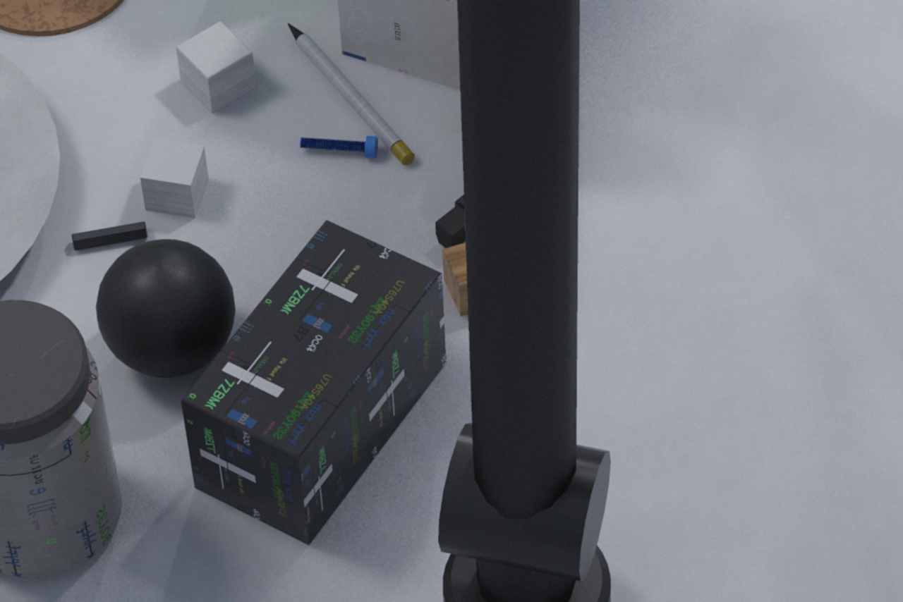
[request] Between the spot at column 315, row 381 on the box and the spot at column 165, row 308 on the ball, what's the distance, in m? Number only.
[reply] 0.09
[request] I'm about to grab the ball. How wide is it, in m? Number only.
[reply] 0.07
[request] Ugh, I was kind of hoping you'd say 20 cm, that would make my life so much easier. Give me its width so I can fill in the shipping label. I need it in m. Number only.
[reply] 0.07
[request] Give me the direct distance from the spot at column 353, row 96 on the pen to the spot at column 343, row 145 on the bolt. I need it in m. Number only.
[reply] 0.03
